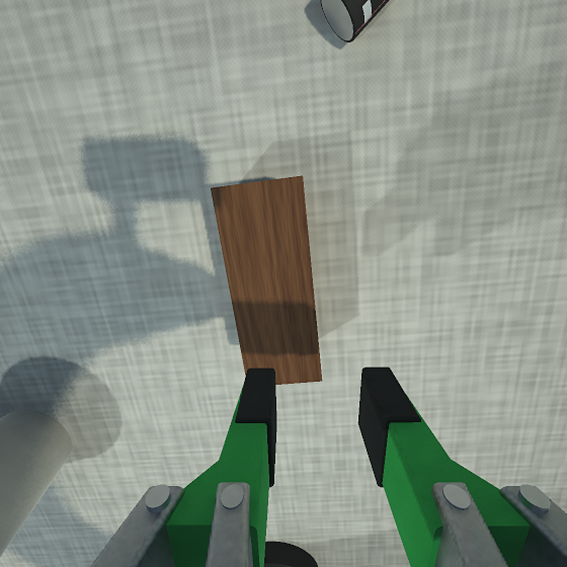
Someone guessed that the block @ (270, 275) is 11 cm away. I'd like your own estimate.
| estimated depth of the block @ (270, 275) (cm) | 14 |
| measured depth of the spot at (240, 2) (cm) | 15 |
